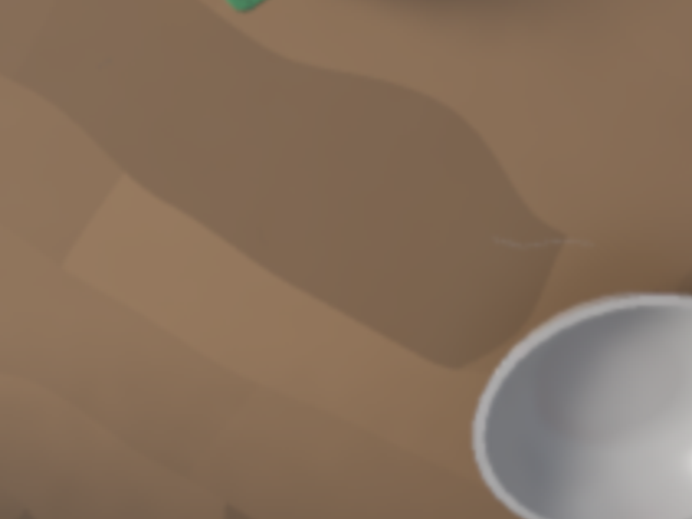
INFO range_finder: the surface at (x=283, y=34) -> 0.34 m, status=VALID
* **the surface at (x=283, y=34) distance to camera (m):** 0.34
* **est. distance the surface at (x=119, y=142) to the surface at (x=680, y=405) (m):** 0.18
